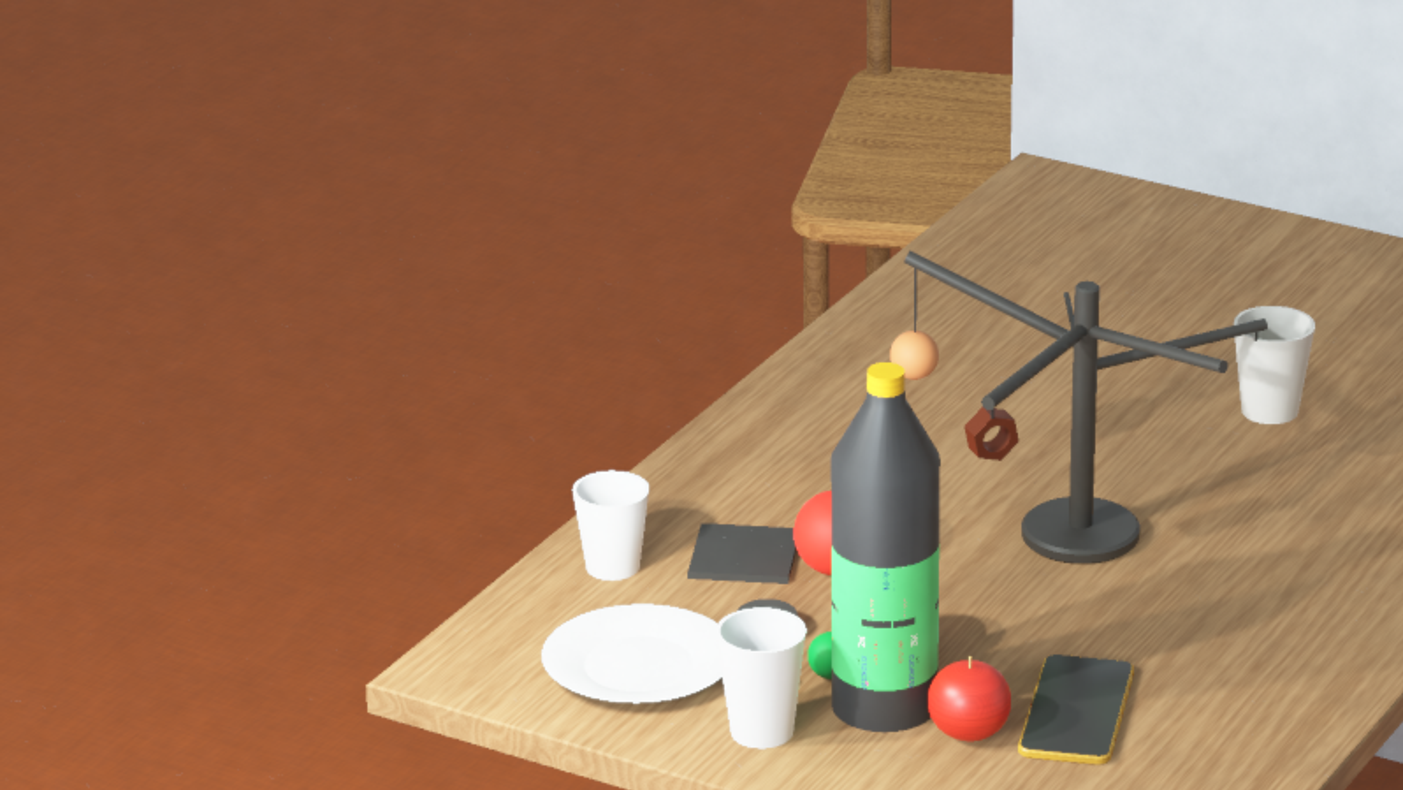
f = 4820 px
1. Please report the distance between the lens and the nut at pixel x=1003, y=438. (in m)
4.06
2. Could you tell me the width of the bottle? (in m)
0.09
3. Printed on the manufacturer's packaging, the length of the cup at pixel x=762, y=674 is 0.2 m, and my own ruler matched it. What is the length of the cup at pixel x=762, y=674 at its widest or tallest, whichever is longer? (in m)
0.2
